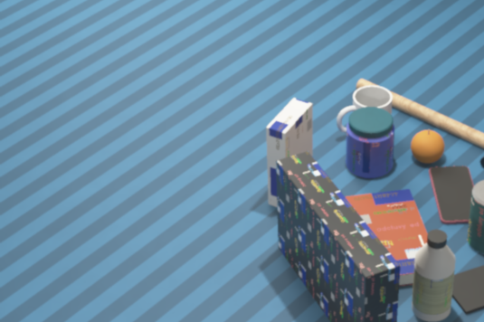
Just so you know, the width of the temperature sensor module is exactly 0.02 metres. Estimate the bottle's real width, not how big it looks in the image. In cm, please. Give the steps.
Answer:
Distance from the camera ≈ 185.1 cm
Endpoints: (413, 273), (453, 277)
Span in pixels = √((453 - 413)² + (277 - 273)²) = 40 px
Focal length ≈ 1210 px
Physical span = distance from the camera · span in pixels / focal length = 185.1 · 40 / 1210 = 6.1 cm
